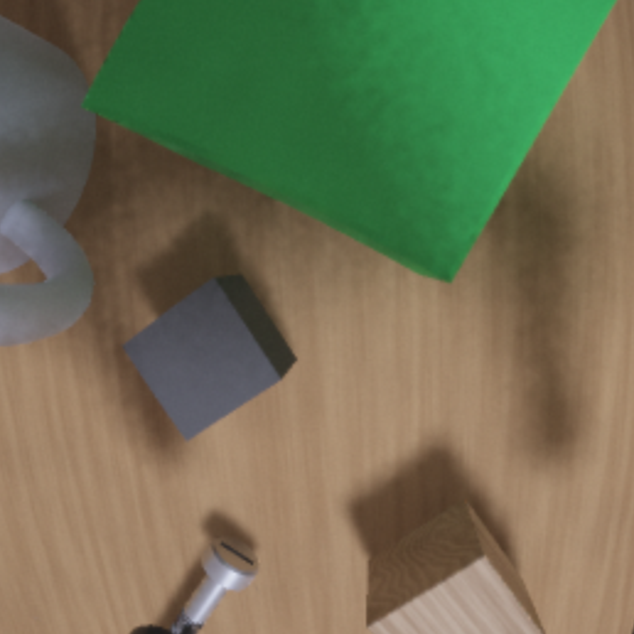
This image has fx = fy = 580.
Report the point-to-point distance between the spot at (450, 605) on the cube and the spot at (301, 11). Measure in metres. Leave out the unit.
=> 0.12
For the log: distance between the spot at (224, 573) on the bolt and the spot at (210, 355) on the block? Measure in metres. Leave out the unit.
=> 0.06
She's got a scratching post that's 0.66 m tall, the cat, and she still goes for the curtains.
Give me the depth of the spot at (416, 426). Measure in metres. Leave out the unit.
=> 0.14
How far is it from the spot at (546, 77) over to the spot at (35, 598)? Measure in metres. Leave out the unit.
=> 0.2
